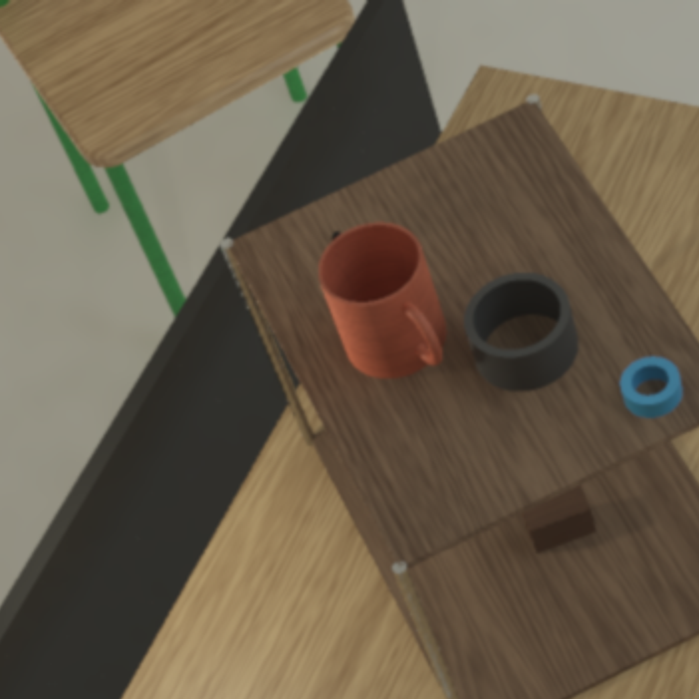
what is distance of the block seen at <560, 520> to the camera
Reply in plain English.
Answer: The depth of the block seen at <560, 520> is 223 centimetres.
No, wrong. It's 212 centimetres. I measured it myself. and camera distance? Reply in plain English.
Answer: Along the camera's viewing axis, the block seen at <560, 520> is 212 centimetres out.
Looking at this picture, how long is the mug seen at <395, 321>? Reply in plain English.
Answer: Along its longest axis, the mug seen at <395, 321> measures 13 centimetres.
